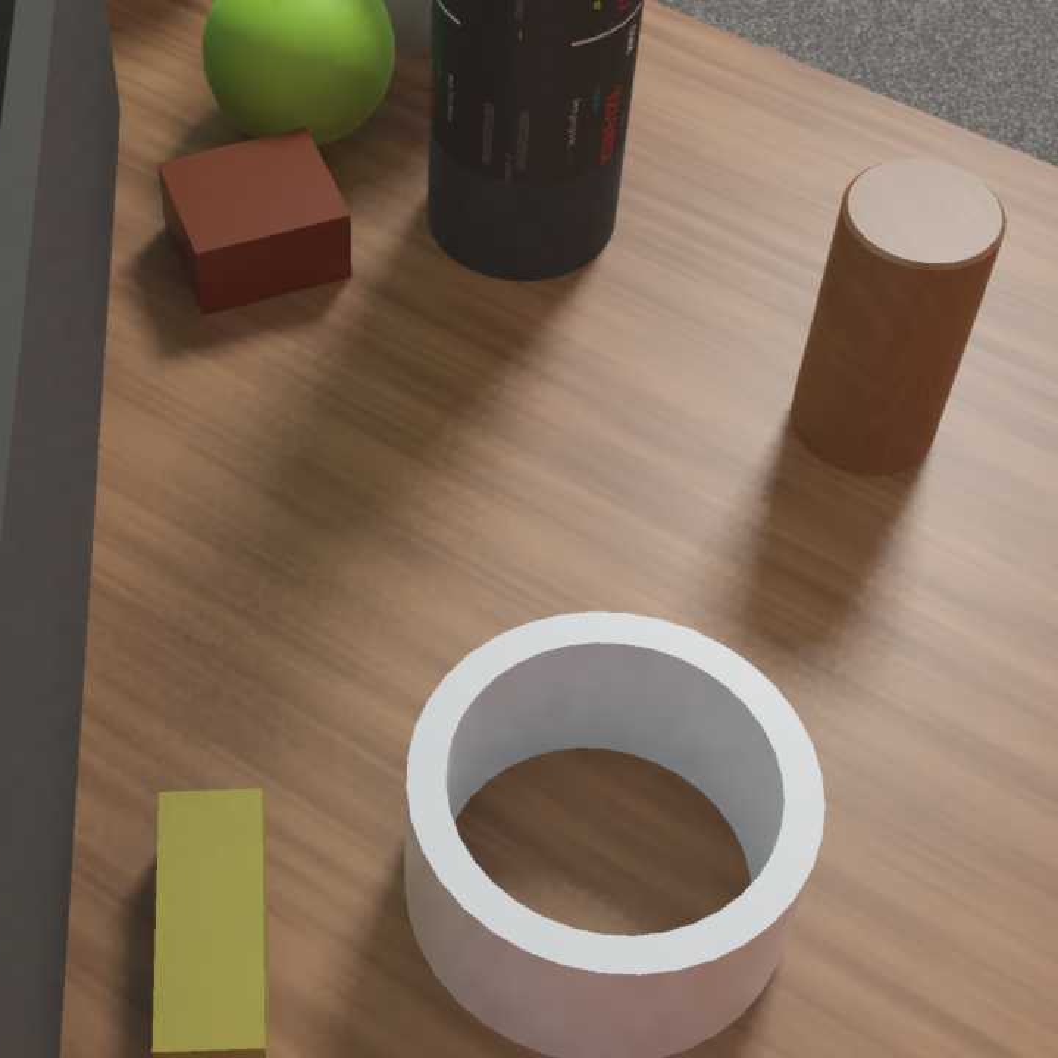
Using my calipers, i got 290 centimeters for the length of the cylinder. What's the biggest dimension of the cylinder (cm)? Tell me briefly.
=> 290 centimeters can't be right. It looks like about 9 centimeters.
